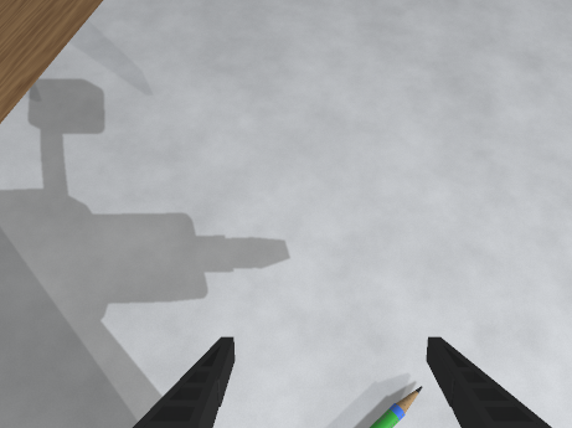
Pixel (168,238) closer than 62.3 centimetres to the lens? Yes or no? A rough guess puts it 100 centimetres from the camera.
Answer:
yes
